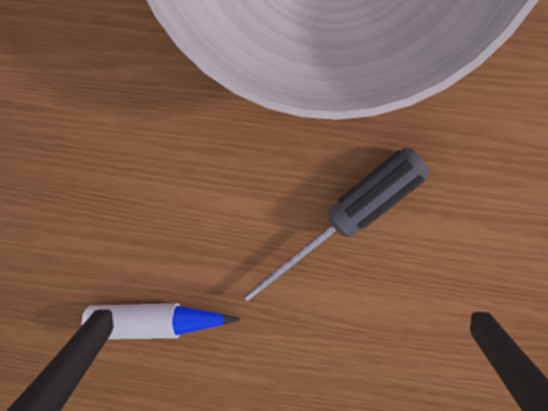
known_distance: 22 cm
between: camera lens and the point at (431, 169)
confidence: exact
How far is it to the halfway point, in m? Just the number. 0.11
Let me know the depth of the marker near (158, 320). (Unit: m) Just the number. 0.239
